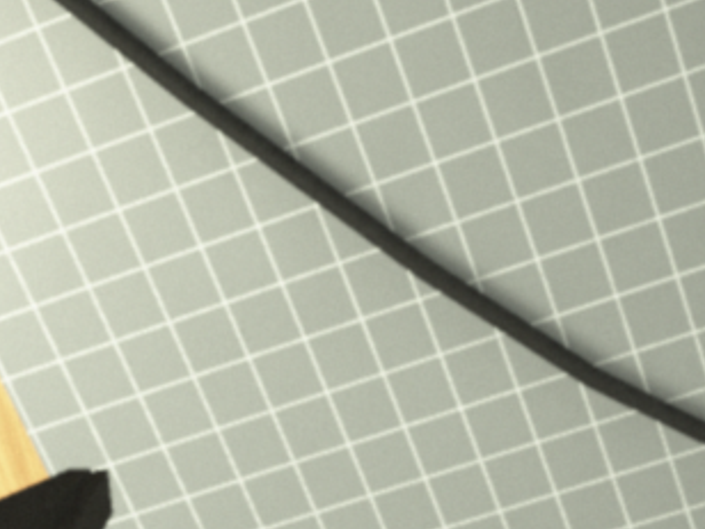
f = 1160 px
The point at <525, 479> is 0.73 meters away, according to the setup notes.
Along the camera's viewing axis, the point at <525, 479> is 0.73 meters out.
